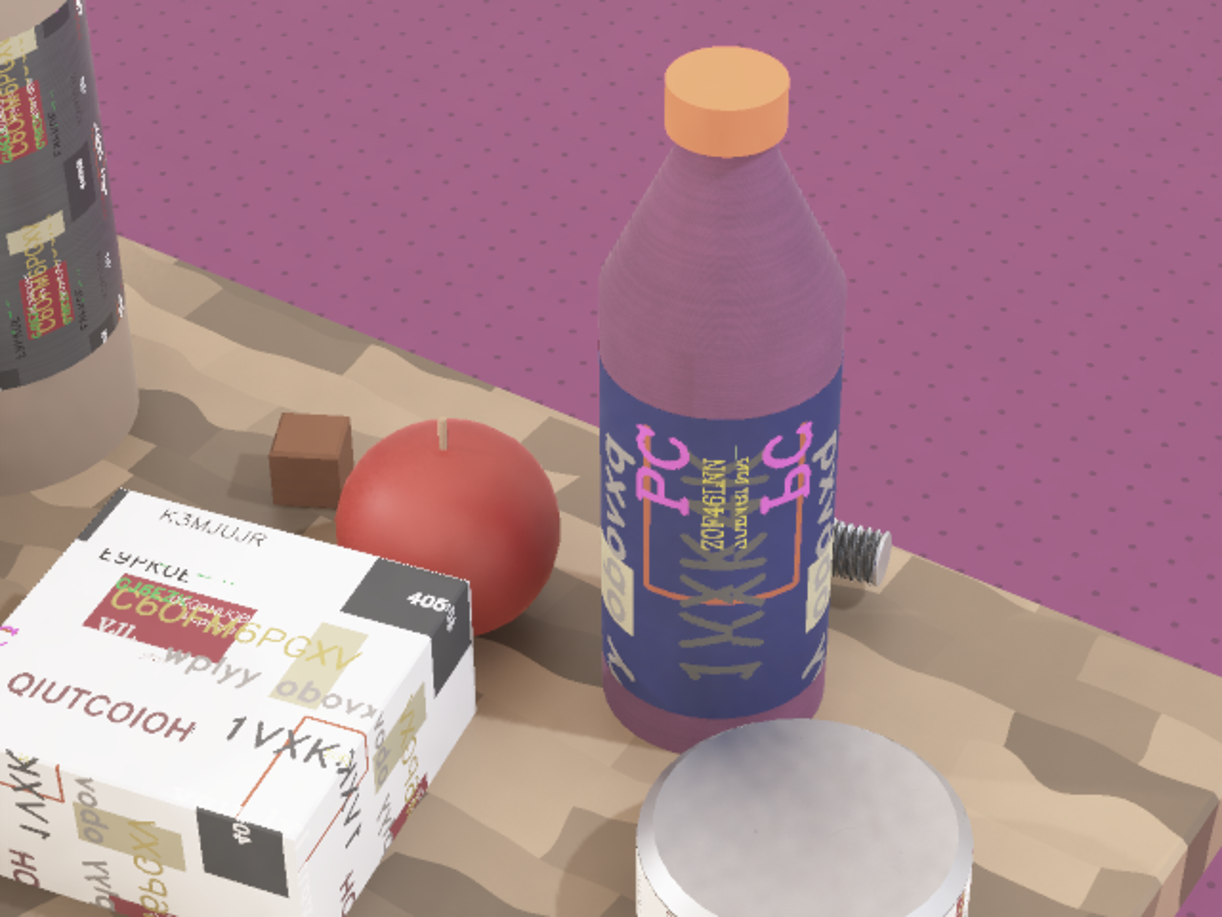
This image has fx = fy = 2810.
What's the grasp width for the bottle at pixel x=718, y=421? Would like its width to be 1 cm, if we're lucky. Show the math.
Distance ≈ 72.3 cm
Edge pixels: (599, 401), (840, 398)
Apparent size = √((840 - 599)² + (401 - 398)²) = 241 px
Actual size = distance × apparent size / focal length = 72.3 × 241 / 2810 = 6.2 cm
